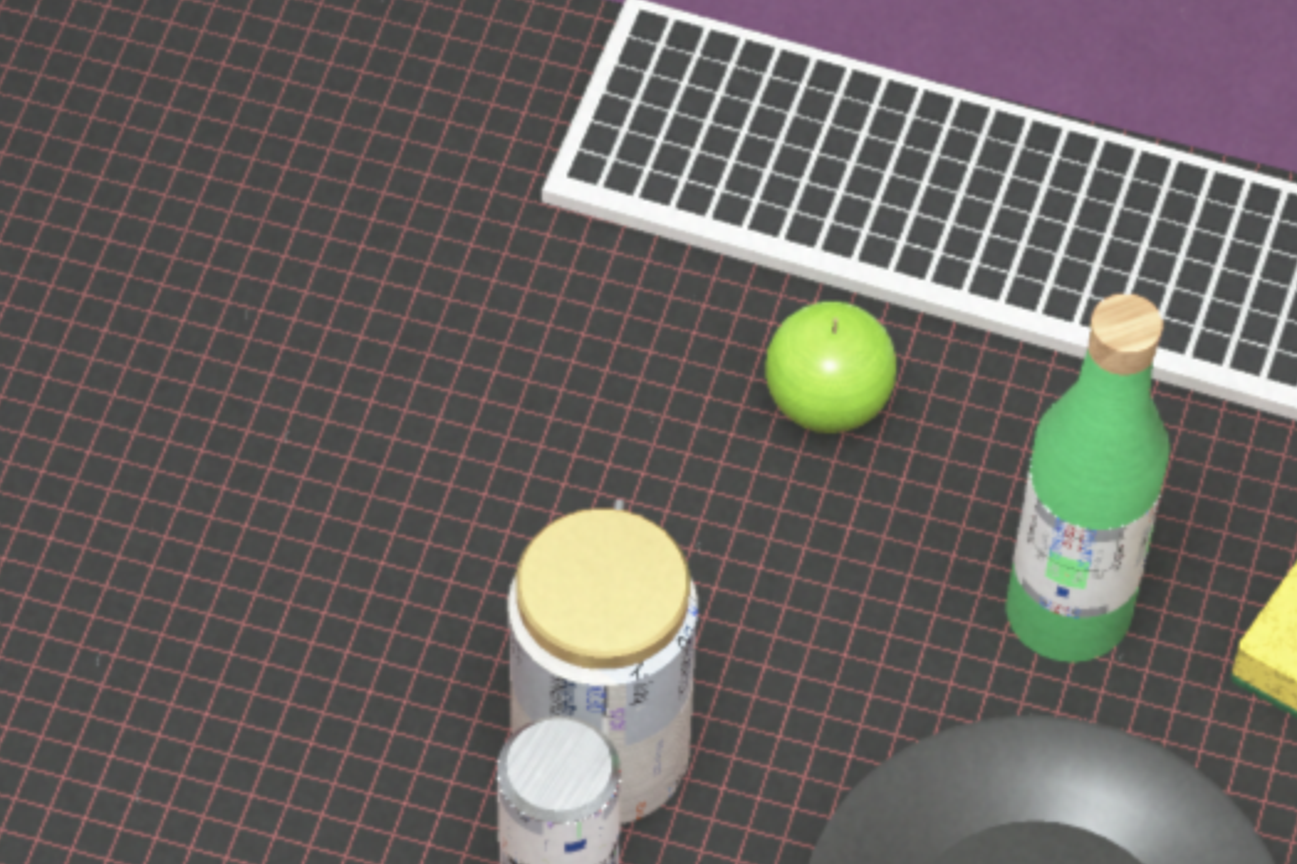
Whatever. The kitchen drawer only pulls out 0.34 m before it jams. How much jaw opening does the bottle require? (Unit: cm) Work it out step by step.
Depth ~ 185.5 cm
Endpoints: (1029, 462), (1160, 492)
Span in the image = sqrt((1160 - 1029)**2 + (492 - 462)**2) = 134 px
Focal length ~ 4170 px
Actual span = depth * span in the image / focal length = 185.5 * 134 / 4170 = 6.0 cm
